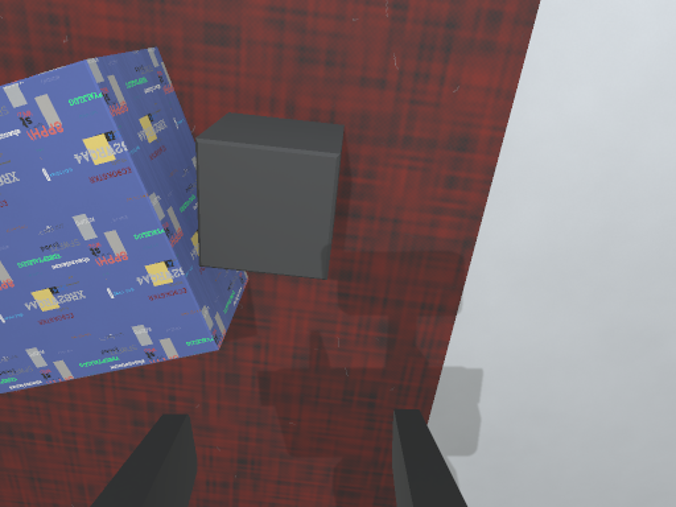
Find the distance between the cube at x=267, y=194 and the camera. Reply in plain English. Its depth is about 20.3 cm.
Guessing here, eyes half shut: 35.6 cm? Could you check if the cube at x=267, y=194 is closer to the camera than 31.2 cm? Yep
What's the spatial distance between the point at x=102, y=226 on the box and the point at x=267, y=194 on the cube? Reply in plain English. ~6.8 cm
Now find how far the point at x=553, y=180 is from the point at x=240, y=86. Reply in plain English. Somewhere around 16.6 cm.
